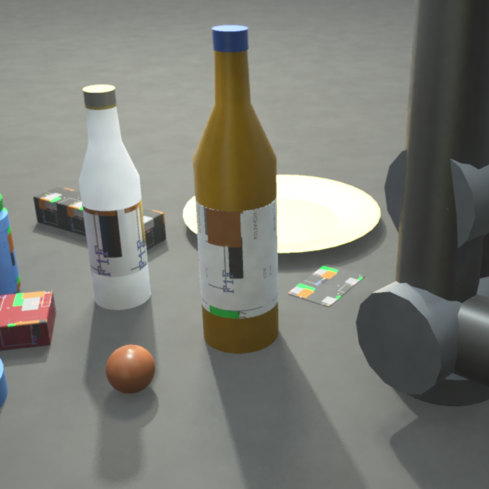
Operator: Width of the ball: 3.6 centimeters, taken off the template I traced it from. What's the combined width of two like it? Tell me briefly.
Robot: Going by the figure you gave, it's 7.2 centimeters.
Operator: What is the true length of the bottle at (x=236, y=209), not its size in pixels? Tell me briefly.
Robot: The span of the bottle at (x=236, y=209) along its longest direction is 26.4 centimeters.
